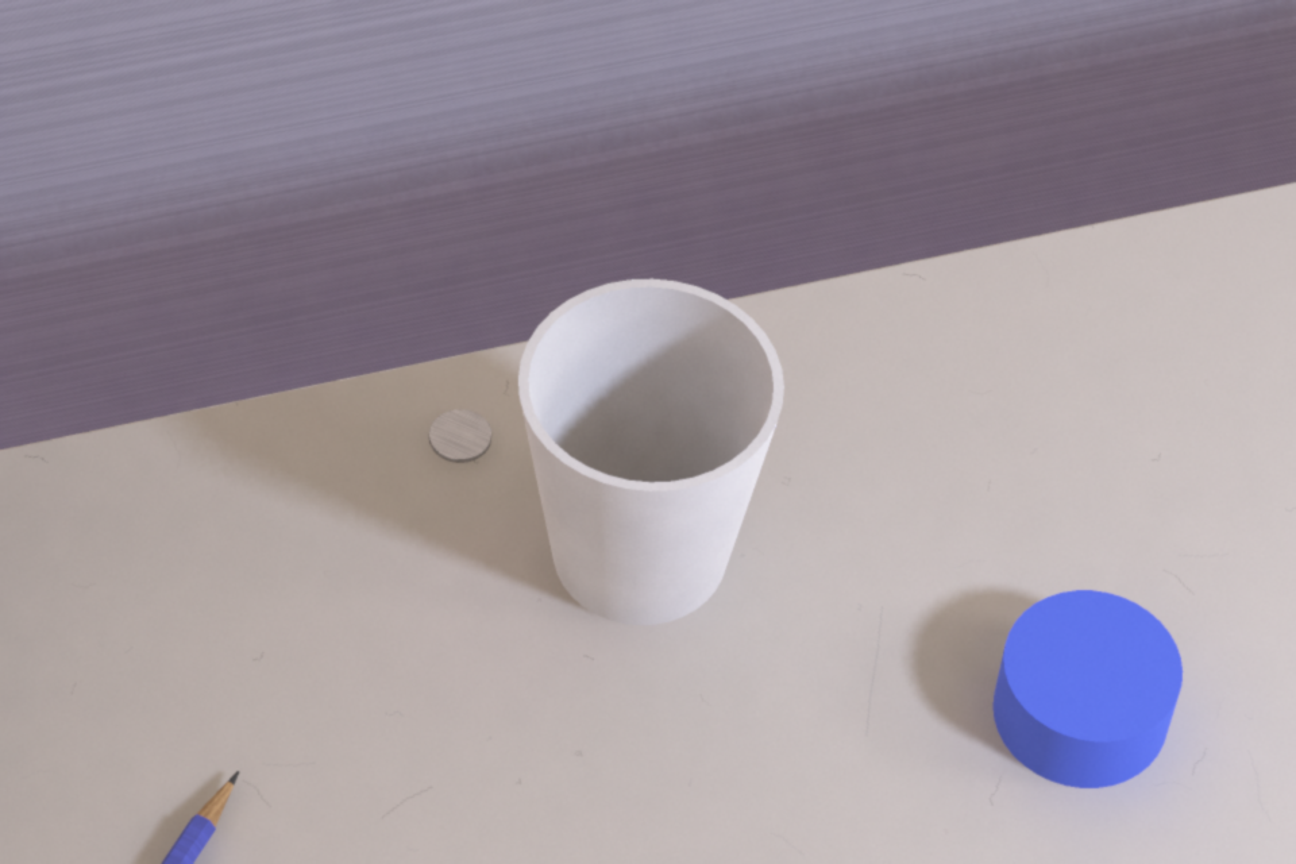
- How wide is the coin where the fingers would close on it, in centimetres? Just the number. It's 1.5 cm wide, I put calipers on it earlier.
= 1.5
